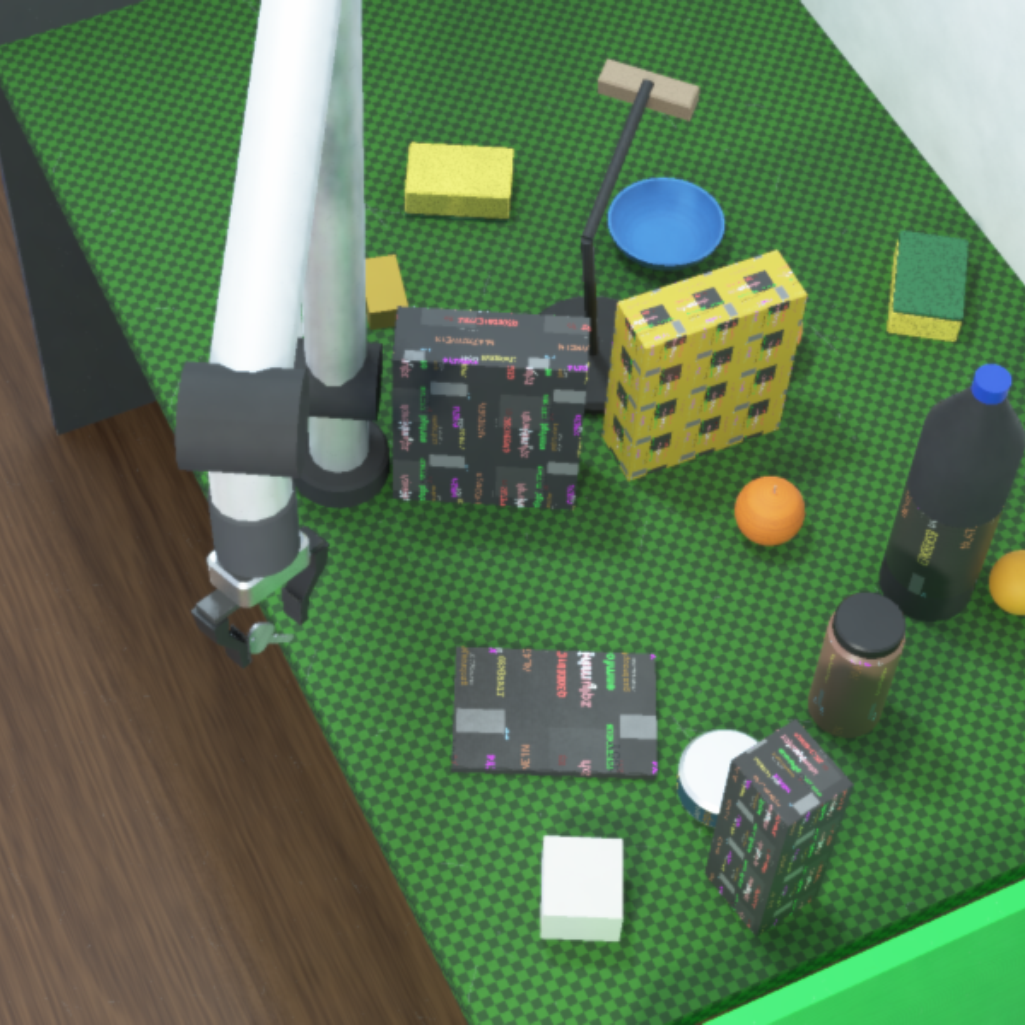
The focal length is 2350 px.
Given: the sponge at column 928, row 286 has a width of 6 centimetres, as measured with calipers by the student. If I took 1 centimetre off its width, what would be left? 5 centimetres
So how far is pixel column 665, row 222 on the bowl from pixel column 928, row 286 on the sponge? 24 centimetres
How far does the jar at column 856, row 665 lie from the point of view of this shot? 168 centimetres
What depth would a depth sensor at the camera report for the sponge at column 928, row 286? 198 centimetres
